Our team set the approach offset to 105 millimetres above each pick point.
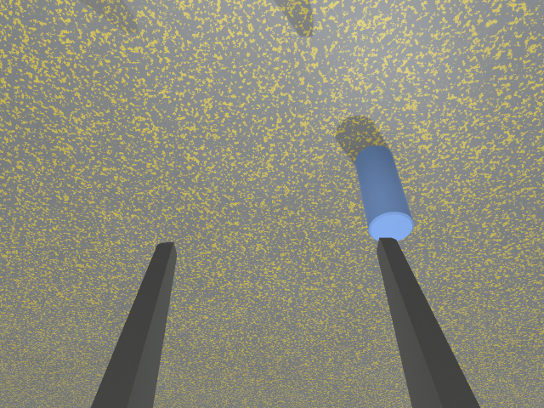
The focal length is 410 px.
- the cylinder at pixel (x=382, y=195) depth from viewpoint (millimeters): 188
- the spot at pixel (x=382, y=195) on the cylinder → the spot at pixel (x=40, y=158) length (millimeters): 189
